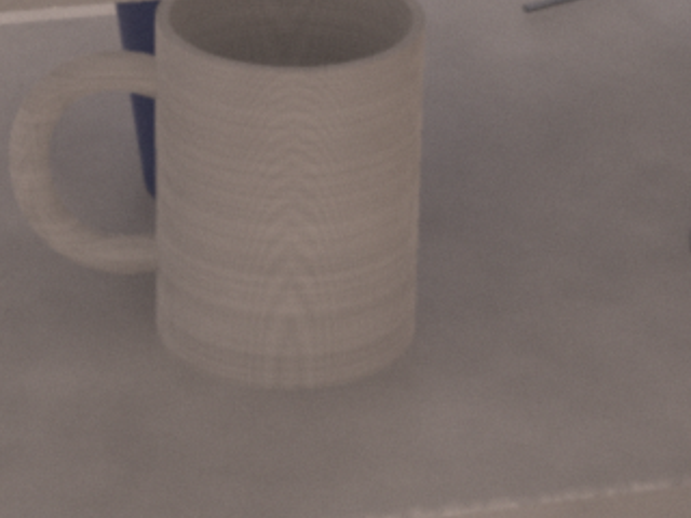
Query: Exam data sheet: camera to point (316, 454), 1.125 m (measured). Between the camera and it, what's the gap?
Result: 1.125 m.
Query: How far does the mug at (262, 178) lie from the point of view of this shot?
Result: Around 1.126 m.
